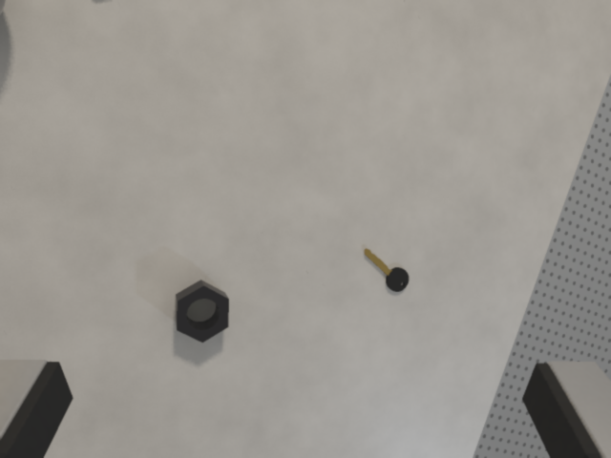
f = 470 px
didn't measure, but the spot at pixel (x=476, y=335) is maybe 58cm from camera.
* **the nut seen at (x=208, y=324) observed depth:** 36.2cm
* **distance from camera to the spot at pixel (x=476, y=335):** 46.1cm
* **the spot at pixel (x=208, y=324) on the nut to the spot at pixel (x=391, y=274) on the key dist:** 16.6cm
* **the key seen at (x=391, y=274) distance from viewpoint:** 41.8cm
